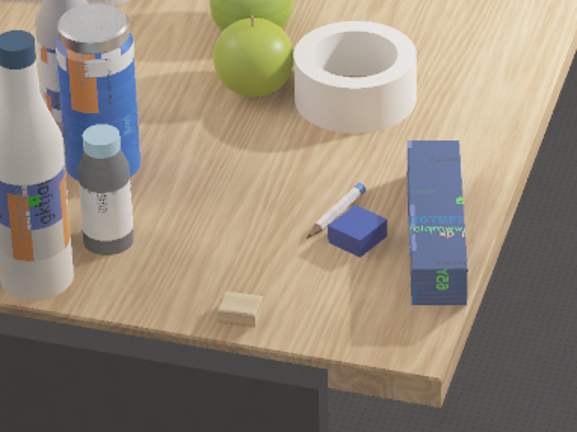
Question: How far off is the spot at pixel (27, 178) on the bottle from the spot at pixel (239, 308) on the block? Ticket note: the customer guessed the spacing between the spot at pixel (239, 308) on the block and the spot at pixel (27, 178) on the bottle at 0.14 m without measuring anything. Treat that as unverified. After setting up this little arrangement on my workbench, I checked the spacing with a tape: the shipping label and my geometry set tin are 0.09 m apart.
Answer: 0.2 m

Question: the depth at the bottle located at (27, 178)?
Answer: 2.11 m

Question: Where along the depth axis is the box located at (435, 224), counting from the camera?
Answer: 2.19 m

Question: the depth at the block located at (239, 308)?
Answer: 2.15 m

